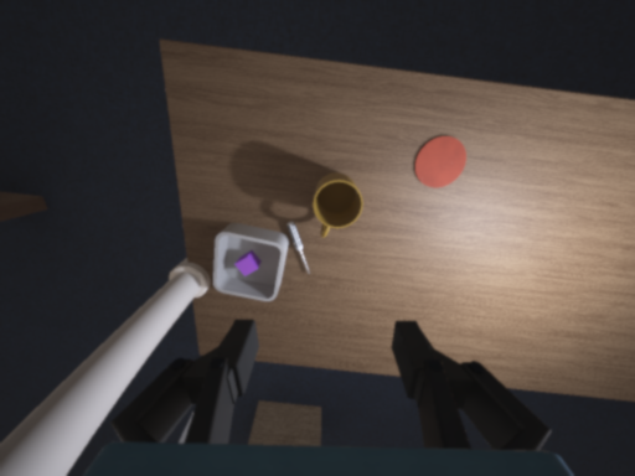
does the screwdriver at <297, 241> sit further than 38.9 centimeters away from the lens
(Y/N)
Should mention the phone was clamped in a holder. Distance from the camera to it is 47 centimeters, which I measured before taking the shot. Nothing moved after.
Y.
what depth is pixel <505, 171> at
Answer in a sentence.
The camera is 41.8 centimeters from pixel <505, 171>.
